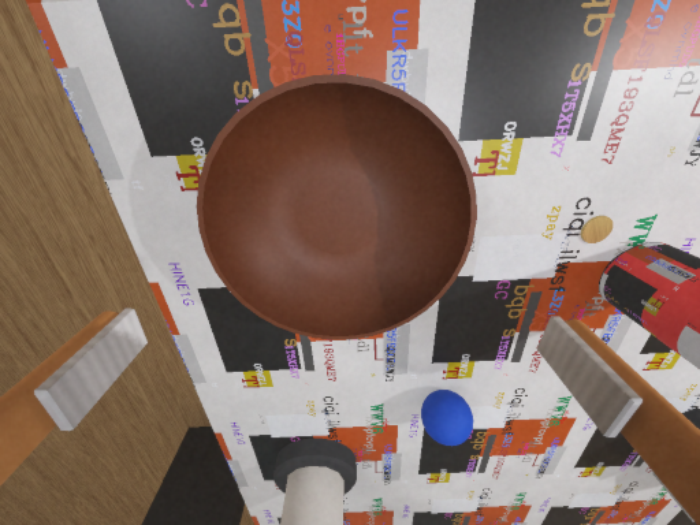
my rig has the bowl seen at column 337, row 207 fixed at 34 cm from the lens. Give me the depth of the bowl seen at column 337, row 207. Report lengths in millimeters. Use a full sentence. The scene depth at the bowl seen at column 337, row 207 is 340 mm.
